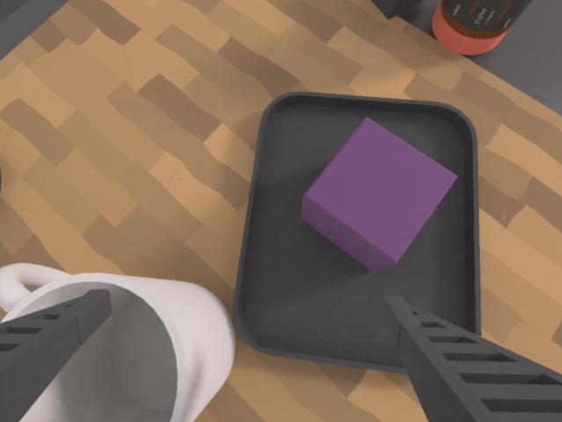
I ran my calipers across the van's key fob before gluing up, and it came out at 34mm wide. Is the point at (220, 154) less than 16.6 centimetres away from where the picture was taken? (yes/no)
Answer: no
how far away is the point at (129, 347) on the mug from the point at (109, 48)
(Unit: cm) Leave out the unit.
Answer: 21.2
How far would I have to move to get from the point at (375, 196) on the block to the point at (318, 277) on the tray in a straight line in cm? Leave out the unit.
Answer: 6.7
